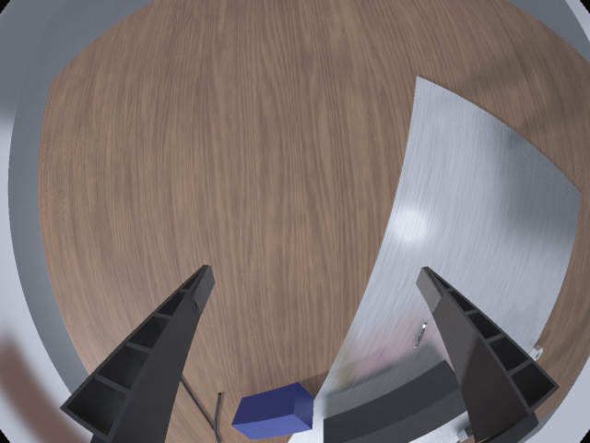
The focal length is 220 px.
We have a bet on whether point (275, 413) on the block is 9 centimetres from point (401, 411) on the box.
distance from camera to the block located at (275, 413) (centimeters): 14
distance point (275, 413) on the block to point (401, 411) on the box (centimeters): 11
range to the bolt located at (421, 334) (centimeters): 14
